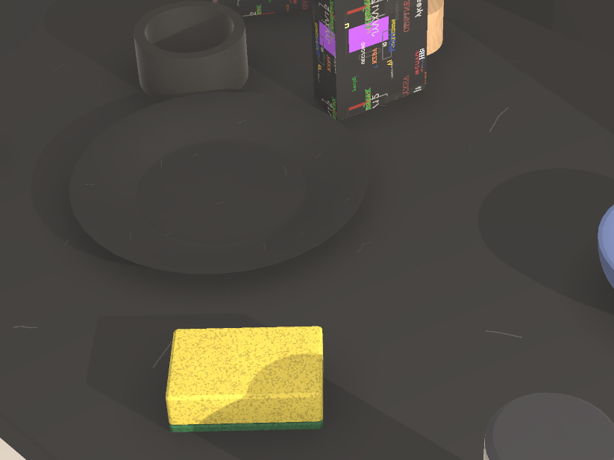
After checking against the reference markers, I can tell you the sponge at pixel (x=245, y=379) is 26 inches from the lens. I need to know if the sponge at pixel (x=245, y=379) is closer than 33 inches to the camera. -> Yes
